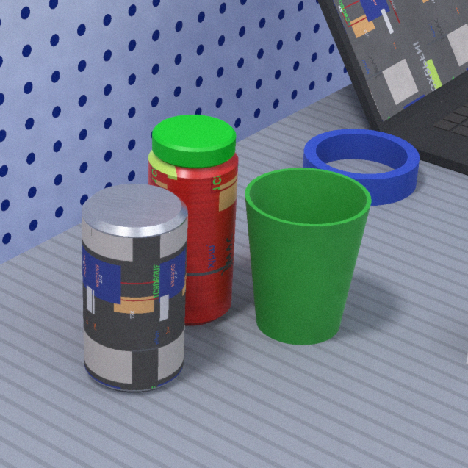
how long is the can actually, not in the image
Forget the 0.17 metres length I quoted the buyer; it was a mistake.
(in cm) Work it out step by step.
Depth ≈ 89.2 cm
Edges: (134, 184), (134, 392)
Span in the image = 392 - 184 = 208 px
Focal length ≈ 1400 px
Real span = depth * span in the image / focal length = 89.2 * 208 / 1400 = 13.3 cm
